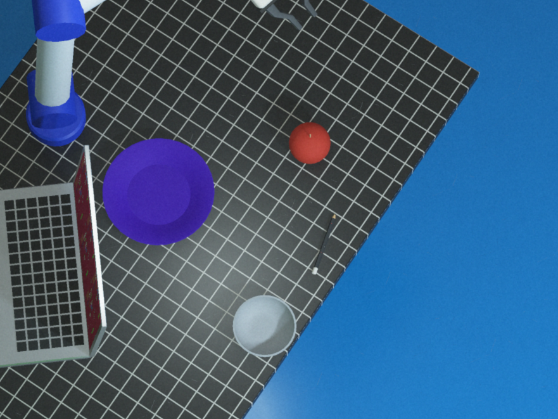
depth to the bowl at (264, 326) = 412 centimetres
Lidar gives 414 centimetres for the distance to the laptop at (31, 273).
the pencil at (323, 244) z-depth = 417 centimetres
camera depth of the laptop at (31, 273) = 414 centimetres
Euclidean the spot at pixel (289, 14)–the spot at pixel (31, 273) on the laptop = 63 centimetres
